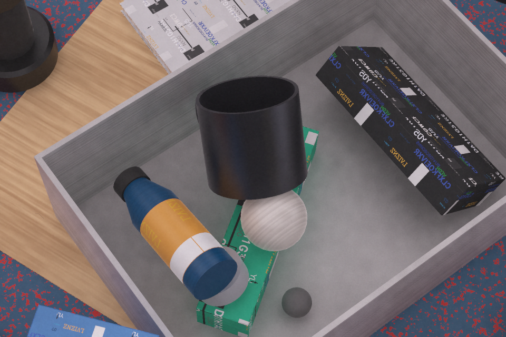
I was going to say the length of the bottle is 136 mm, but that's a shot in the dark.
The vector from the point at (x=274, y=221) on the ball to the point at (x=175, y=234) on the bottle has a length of 83 mm.
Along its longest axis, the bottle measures 134 mm.
